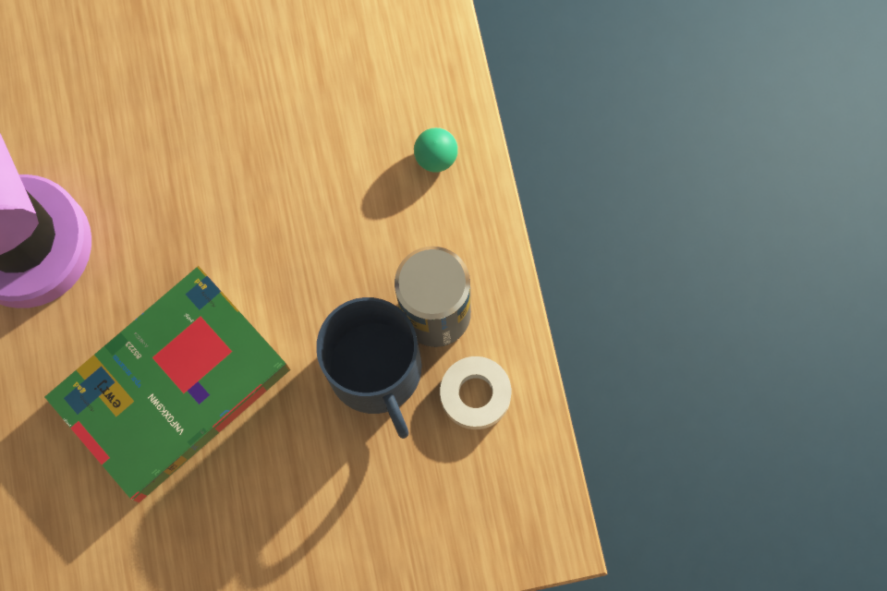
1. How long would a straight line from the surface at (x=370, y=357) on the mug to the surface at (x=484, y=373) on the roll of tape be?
4.3 inches
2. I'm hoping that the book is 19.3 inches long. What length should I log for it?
7.3 inches
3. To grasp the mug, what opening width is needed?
3.8 inches
